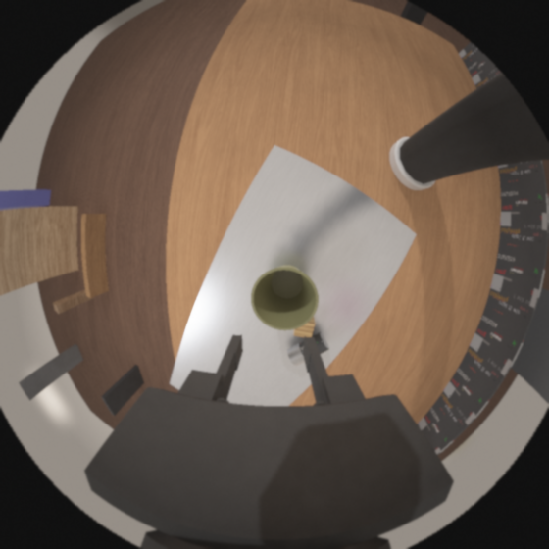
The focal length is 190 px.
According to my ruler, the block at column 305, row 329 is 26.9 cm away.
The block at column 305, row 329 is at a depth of 26.9 cm.
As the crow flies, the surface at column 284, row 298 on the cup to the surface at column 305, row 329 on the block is 5.7 cm.
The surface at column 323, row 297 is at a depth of 28.3 cm.
